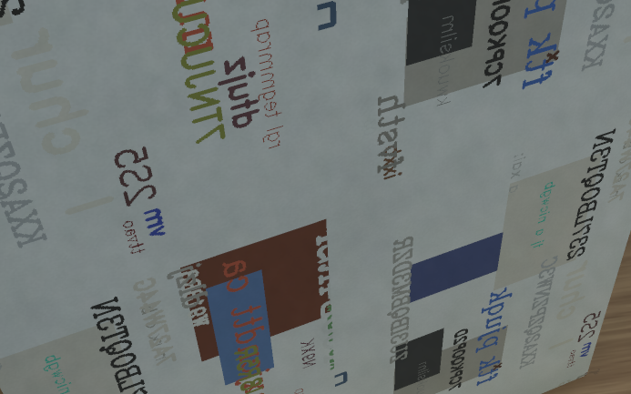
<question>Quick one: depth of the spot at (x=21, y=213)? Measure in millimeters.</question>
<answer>203</answer>
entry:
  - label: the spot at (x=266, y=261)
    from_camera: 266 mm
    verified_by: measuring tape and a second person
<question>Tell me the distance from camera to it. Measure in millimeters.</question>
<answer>266</answer>
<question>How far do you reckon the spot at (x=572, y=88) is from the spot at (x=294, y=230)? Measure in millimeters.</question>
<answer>88</answer>
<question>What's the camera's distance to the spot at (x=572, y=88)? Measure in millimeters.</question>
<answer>264</answer>
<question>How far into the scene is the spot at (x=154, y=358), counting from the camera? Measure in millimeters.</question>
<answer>278</answer>
